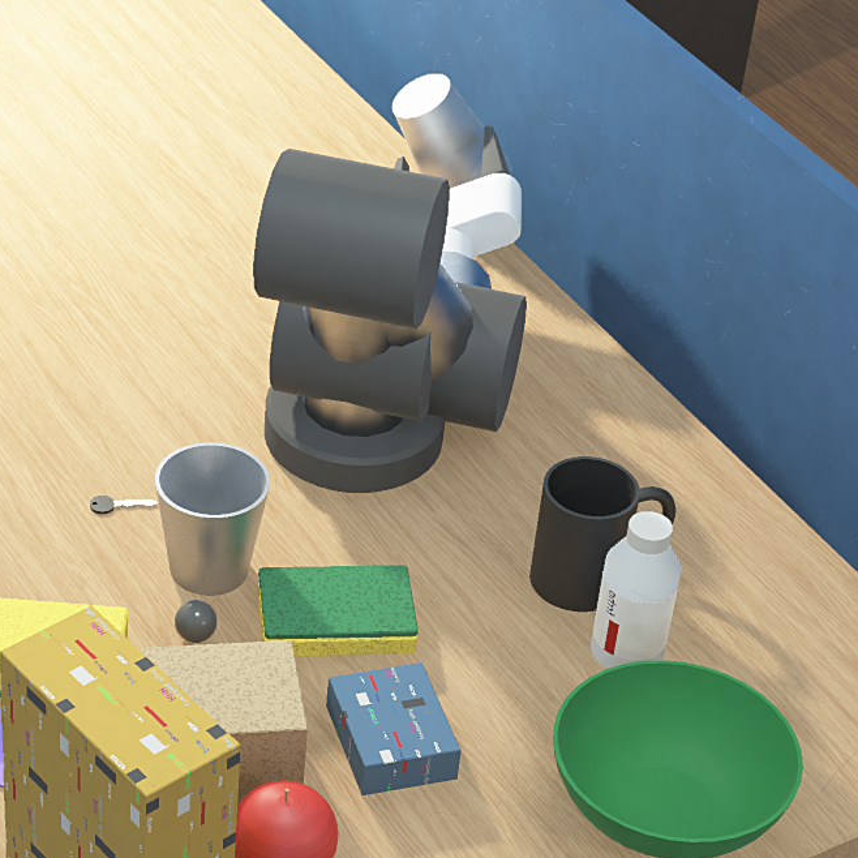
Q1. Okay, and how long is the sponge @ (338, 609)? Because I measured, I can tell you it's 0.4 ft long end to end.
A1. 0.4 ft

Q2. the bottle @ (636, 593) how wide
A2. 0.2 ft

